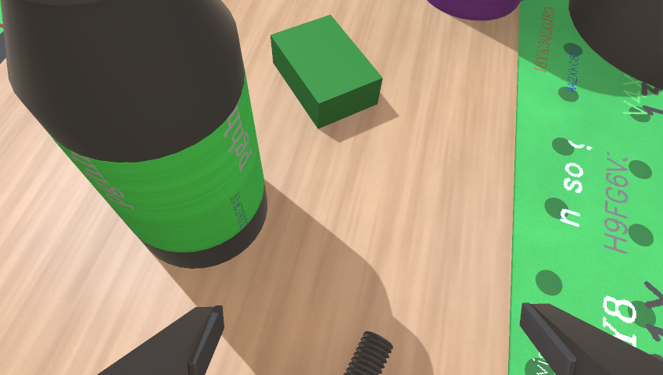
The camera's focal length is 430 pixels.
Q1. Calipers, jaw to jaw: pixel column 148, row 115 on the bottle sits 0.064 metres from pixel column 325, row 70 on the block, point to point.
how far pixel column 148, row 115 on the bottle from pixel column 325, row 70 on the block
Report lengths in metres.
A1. 0.064 metres.

